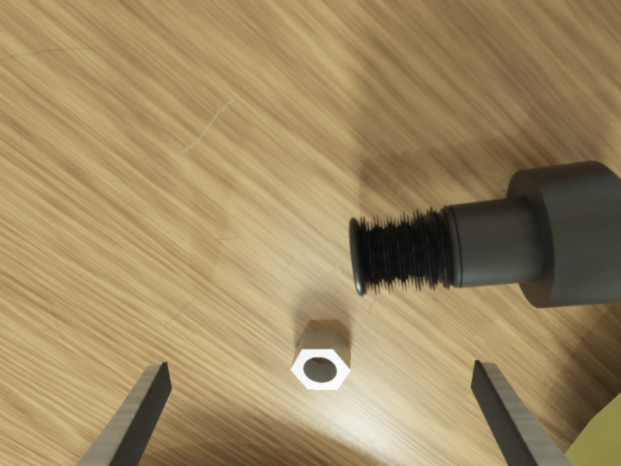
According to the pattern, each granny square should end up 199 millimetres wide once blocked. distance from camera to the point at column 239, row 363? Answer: 140 millimetres
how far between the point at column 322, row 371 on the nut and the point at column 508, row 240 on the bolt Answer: 75 millimetres
